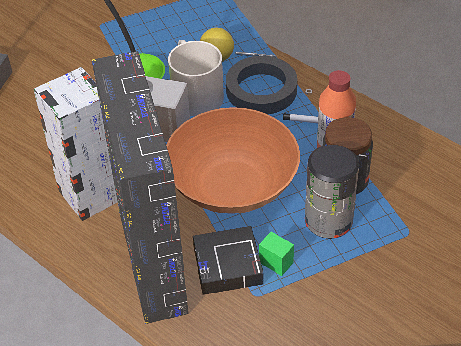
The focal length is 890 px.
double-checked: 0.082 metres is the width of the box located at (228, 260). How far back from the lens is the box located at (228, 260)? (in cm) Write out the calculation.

True span = 8.2 cm, as given
Endpoints: (197, 265), (258, 254)
Apparent span = √((258 − 197)² + (265 − 254)²) = 62 px
Depth = focal length × true span ÷ apparent span = 890 × 8.2 ÷ 62 = 117.7 cm
